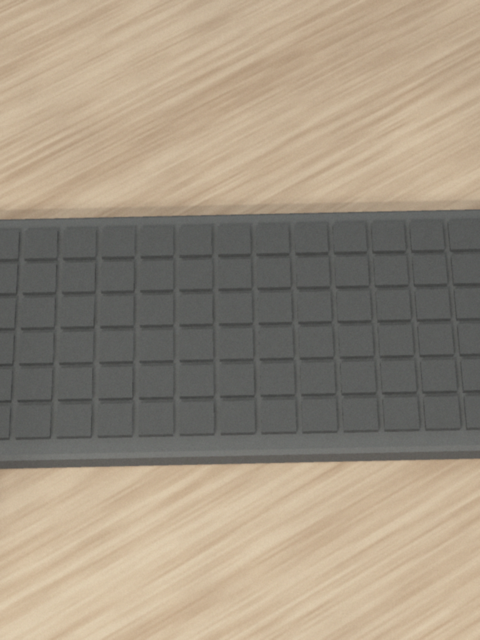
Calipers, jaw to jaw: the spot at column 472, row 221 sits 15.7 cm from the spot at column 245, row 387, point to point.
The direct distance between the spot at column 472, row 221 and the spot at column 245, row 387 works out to 15.7 cm.
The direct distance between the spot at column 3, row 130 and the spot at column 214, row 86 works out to 12.4 cm.
